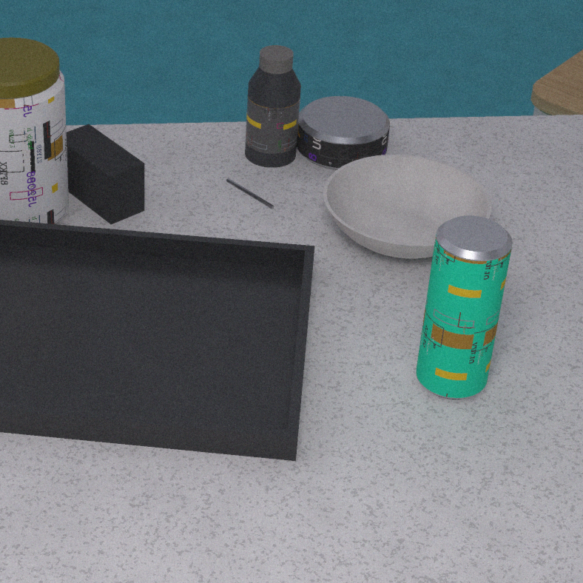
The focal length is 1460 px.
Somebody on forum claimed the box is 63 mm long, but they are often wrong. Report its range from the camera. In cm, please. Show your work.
Real size ≈ 8.6 cm
Edges: (66, 147), (144, 207)
Apparent size = √((144 − 66)² + (207 − 147)²) = 98 px
Distance from the camera = focal length × real size ÷ apparent size = 1460 × 8.6 ÷ 98 = 128.1 cm
